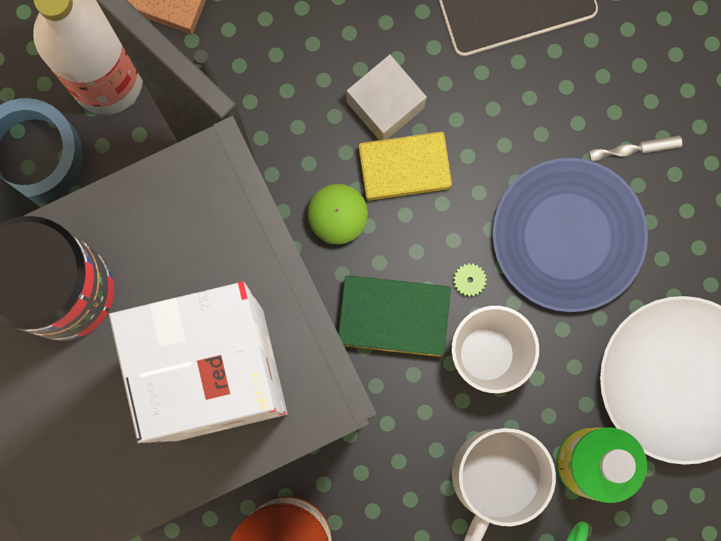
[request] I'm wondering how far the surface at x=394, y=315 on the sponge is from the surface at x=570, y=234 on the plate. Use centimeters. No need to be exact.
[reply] 20 centimeters
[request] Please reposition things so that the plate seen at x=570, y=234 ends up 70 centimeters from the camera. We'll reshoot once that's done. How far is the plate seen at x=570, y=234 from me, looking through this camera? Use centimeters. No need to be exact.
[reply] 160 centimeters
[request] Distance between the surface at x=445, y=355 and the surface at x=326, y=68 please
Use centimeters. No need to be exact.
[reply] 32 centimeters
